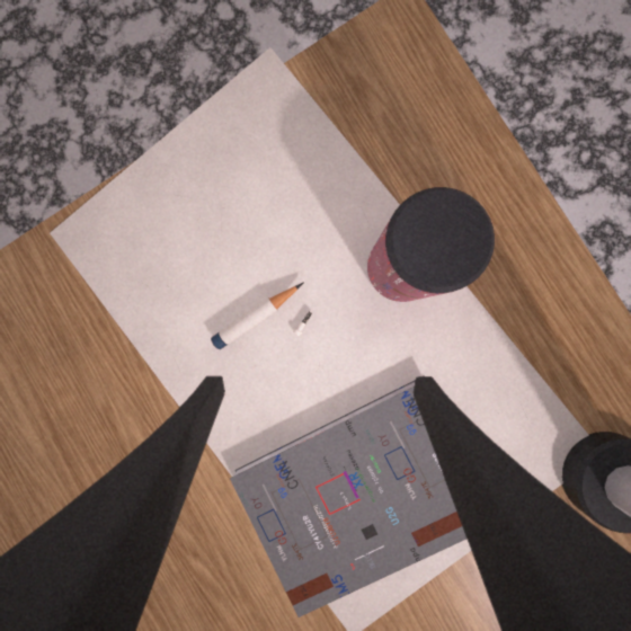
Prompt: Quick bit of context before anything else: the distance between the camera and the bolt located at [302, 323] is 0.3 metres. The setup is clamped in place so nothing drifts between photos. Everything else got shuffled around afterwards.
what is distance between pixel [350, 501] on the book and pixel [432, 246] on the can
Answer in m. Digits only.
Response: 0.257

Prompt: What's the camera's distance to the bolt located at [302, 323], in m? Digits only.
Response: 0.3

